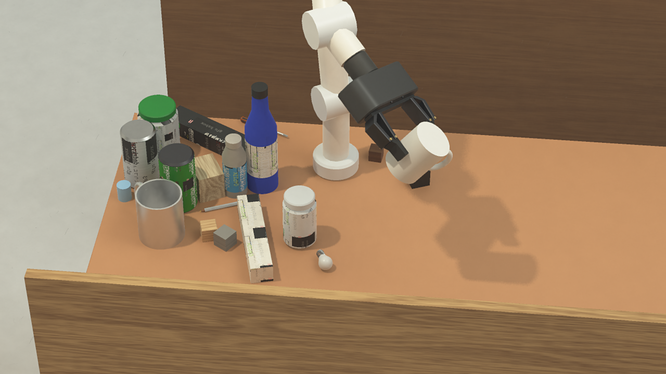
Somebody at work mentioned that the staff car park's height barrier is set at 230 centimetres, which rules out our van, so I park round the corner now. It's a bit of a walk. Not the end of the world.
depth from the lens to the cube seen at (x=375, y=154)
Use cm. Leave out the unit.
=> 315
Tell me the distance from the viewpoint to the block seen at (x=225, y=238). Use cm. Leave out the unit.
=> 295
